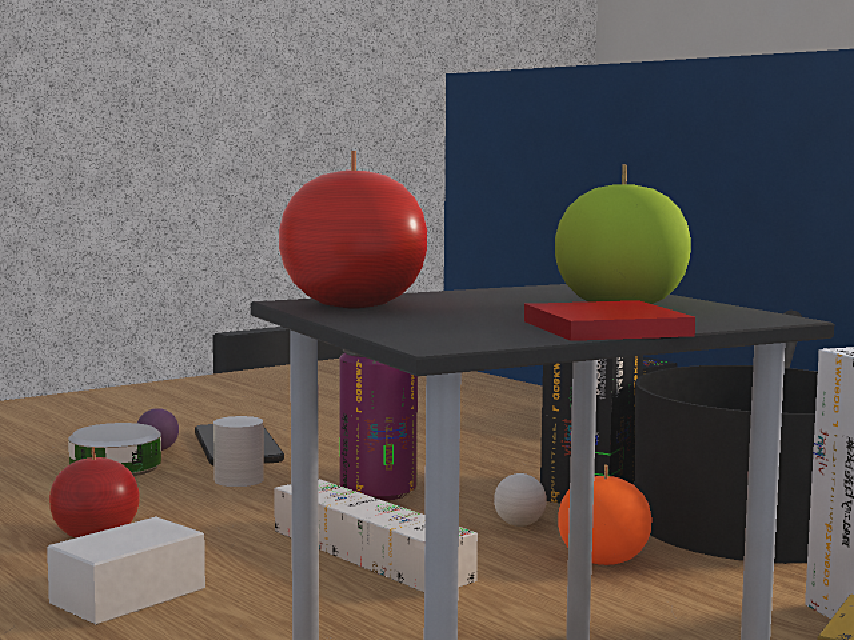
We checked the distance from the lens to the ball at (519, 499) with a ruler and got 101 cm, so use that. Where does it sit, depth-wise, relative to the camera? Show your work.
Depth = 101.0 cm (from the question)
Answer: 101.0 cm
